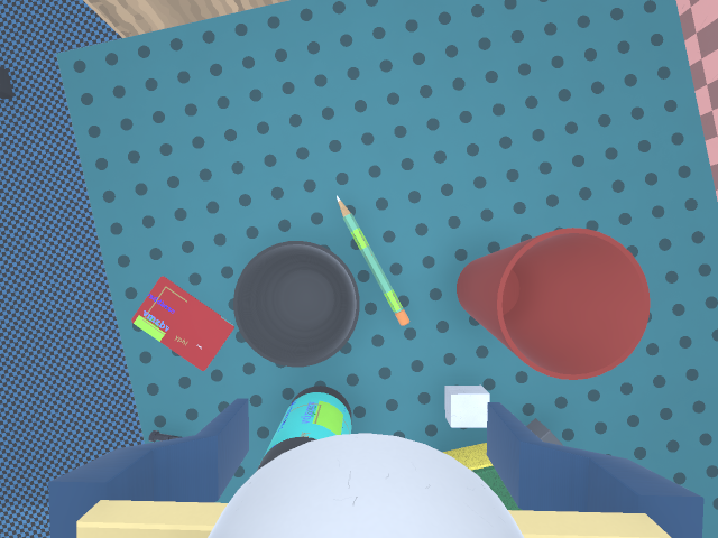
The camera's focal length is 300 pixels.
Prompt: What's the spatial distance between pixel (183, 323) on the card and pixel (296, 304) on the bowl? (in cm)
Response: 11.1 cm

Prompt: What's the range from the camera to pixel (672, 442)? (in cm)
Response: 28.8 cm

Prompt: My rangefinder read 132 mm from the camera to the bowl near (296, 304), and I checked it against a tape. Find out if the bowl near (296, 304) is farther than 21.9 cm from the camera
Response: no

